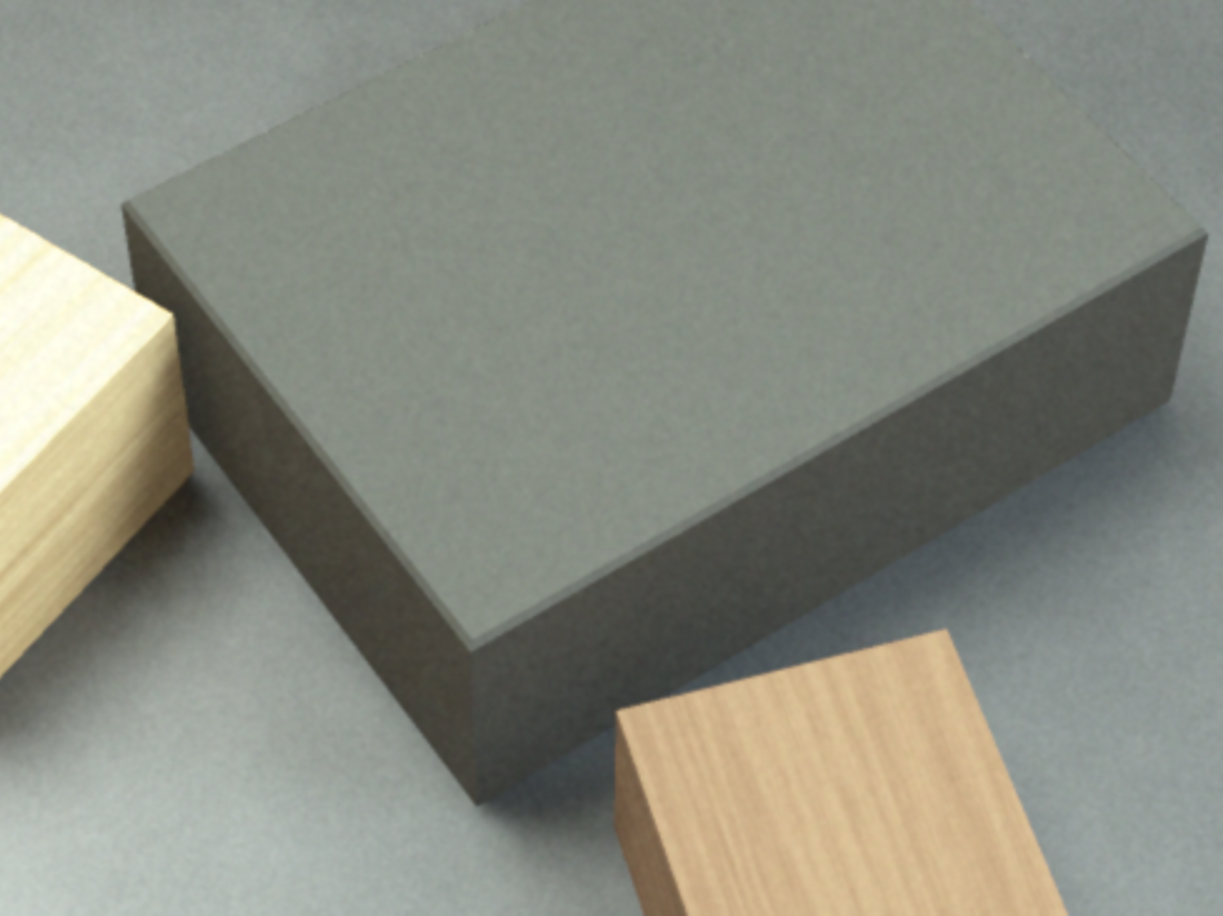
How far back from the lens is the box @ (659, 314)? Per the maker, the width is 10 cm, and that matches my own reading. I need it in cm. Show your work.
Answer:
Actual size = 10.0 cm (from the question)
Endpoints: (266, 524), (1041, 70)
Apparent size = √((1041 − 266)² + (524 − 70)²) = 898 px
Focal length ≈ 3480 px
Depth = focal length × actual size ÷ apparent size = 3480 × 10.0 ÷ 898 = 38.8 cm
